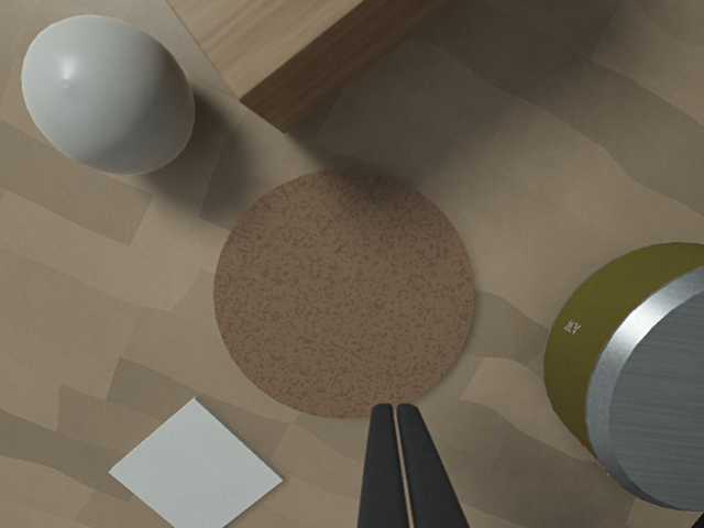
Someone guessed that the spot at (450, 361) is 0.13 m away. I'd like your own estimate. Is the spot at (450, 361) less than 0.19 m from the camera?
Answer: Yes
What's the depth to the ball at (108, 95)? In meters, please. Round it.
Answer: 0.09
